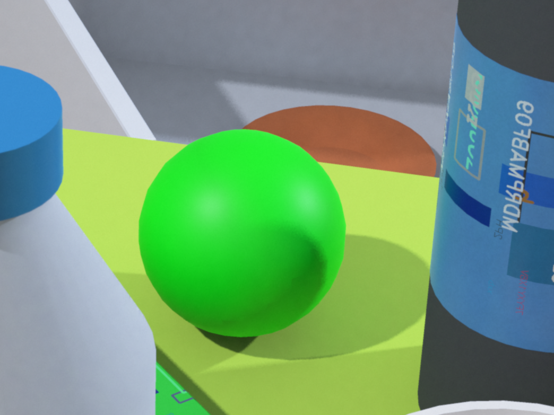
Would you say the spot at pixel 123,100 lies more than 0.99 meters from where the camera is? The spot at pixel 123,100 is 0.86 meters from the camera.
no

